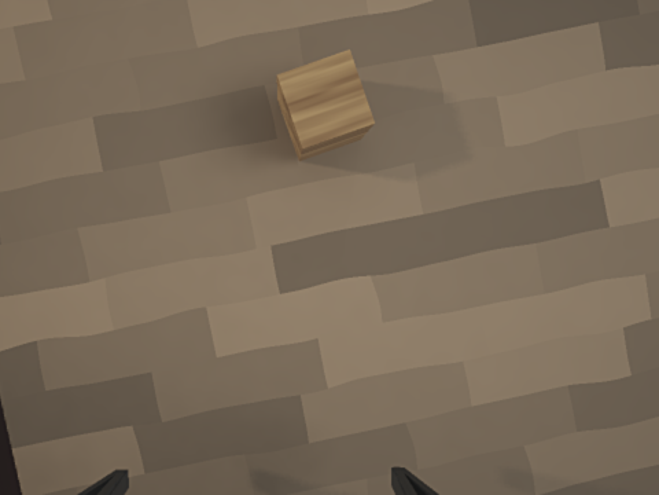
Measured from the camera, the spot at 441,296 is 7.7 inches away.
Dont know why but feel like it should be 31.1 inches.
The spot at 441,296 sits 7.7 inches from the camera.
